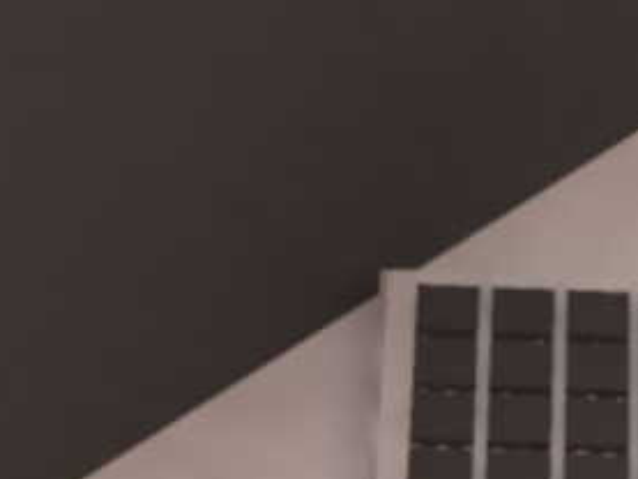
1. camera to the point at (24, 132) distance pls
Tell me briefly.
The point at (24, 132) sits about 1059 mm away.
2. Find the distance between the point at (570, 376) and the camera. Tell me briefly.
That's 1154 mm.
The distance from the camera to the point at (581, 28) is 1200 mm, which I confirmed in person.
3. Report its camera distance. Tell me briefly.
The camera is 1200 mm from the point at (581, 28).
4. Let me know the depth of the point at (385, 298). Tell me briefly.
Depth: 1182 mm.
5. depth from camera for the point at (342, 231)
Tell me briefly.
That's 1174 mm.
